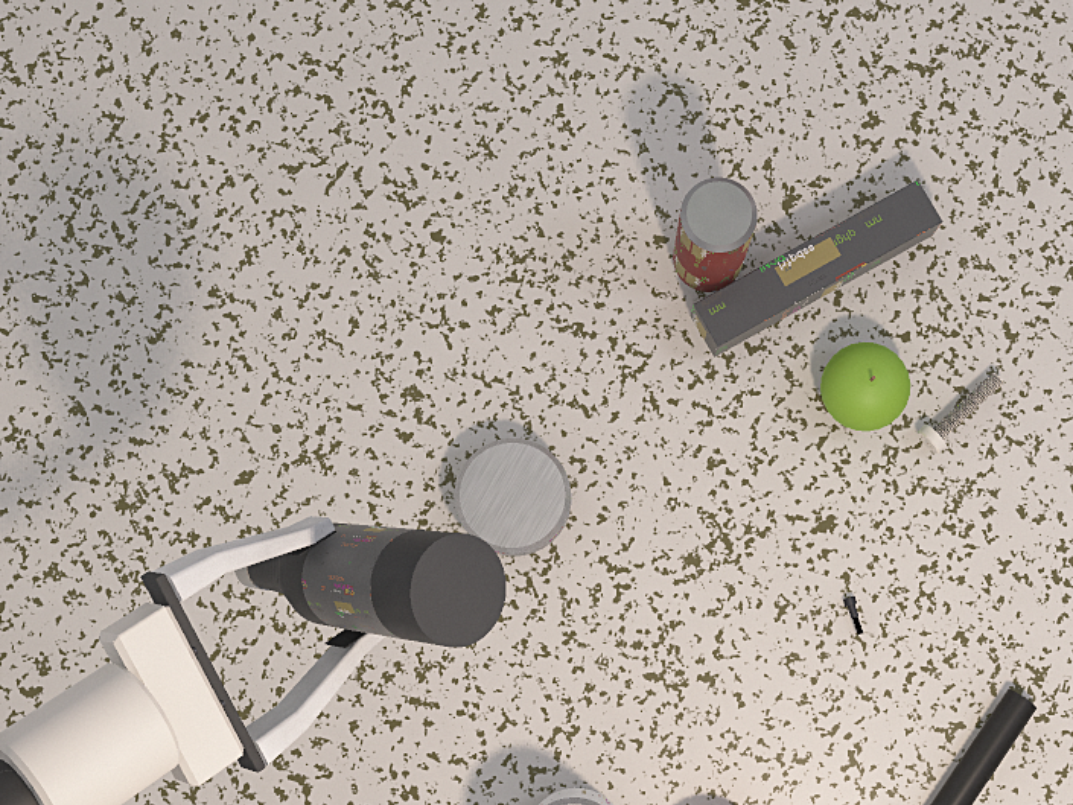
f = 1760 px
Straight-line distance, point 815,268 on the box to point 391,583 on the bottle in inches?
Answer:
19.8 in.
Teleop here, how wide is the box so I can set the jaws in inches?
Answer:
1.6 in.
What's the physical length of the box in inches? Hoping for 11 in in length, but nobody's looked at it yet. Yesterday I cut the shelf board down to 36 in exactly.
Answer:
7.7 in.
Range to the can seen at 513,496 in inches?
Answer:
50.5 in.
